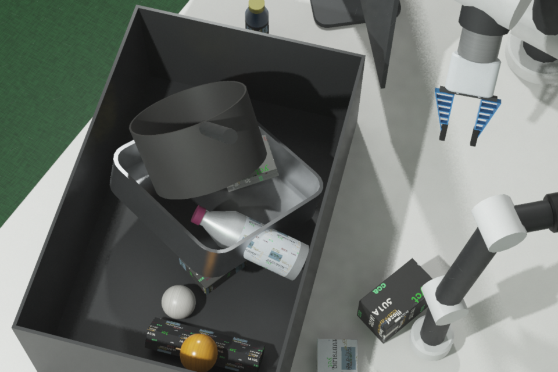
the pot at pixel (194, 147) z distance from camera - 1.8 m.
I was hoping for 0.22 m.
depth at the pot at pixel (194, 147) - 1.8 m.
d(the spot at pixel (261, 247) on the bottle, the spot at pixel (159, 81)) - 0.46 m.
